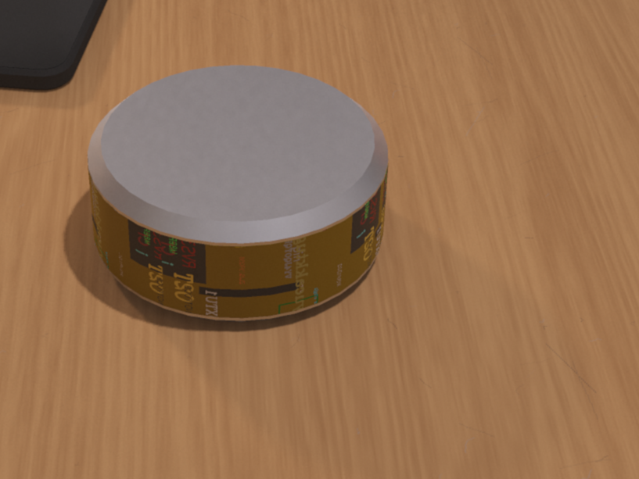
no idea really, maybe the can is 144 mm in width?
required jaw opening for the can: 81 mm
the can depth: 384 mm
